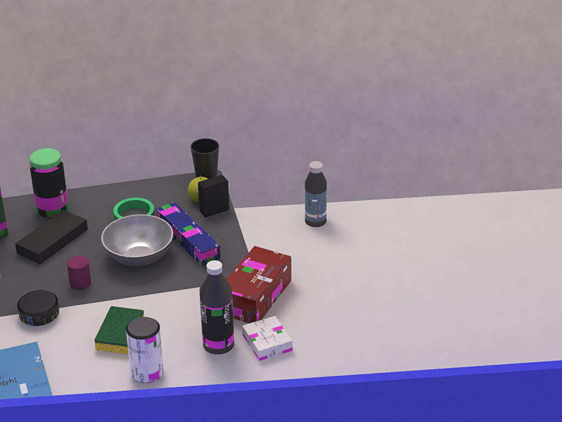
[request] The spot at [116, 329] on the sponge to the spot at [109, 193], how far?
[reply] 0.54 metres
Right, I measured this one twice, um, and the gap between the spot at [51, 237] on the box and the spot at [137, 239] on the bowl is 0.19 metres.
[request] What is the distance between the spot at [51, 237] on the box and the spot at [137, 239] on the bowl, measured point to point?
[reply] 0.19 metres
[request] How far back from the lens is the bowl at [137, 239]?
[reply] 2.83 metres
